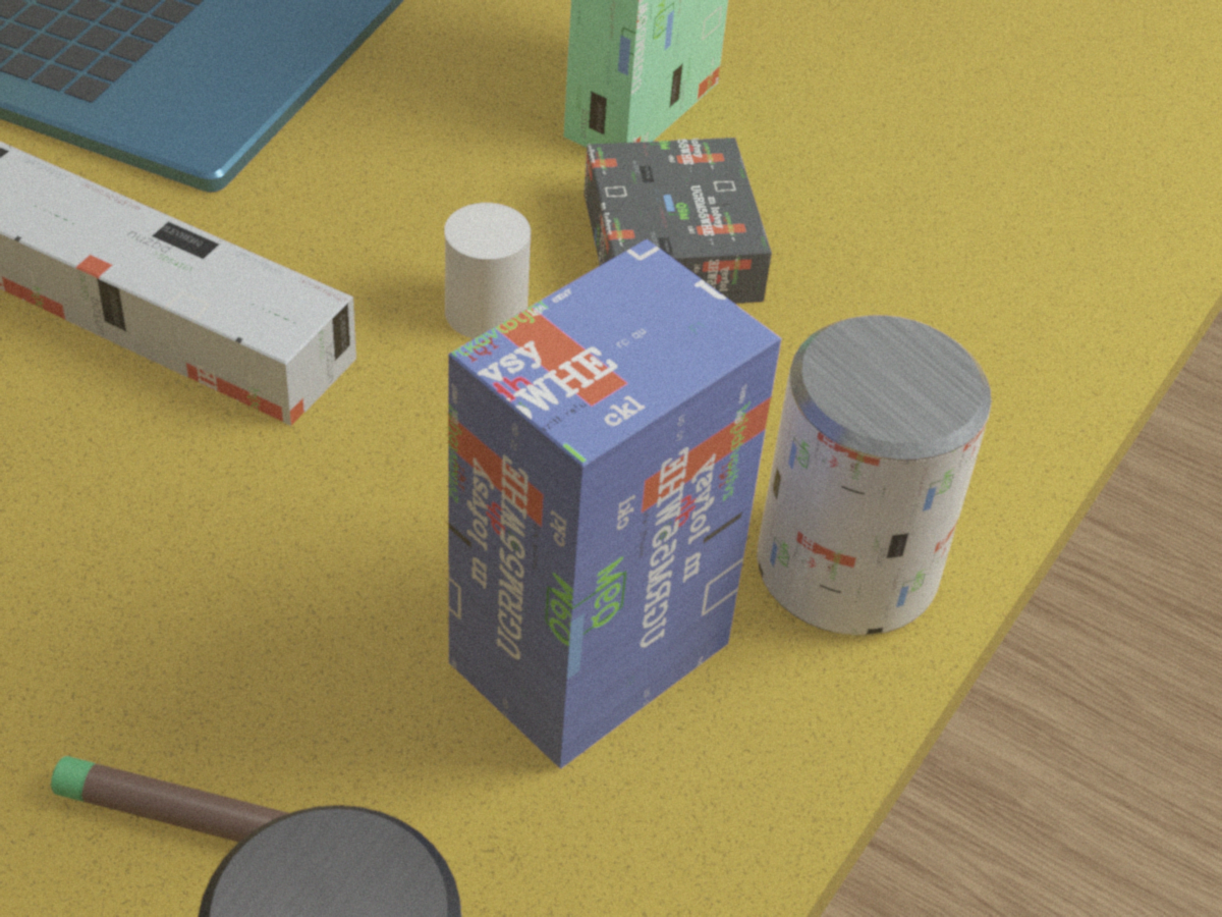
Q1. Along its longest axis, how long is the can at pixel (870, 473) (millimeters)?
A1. The longest visible dimension of the can at pixel (870, 473) is 125 millimetres.

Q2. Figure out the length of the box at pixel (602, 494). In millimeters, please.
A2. The overall length of the box at pixel (602, 494) works out to 190 millimetres.

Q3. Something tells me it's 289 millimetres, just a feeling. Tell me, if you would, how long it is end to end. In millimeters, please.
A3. The span of the box at pixel (602, 494) along its longest direction is 190 millimetres.

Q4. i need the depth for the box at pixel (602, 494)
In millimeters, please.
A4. The scene depth at the box at pixel (602, 494) is 601 millimetres.

